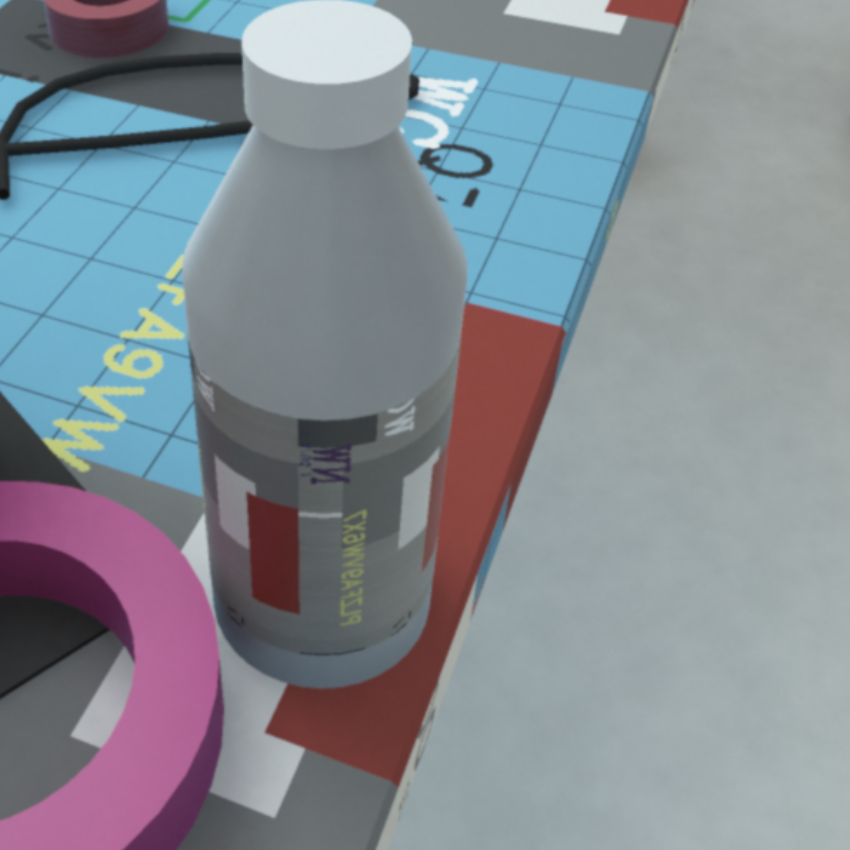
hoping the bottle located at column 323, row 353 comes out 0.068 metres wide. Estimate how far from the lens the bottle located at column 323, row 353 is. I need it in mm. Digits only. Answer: 222
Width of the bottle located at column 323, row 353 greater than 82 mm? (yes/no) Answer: no
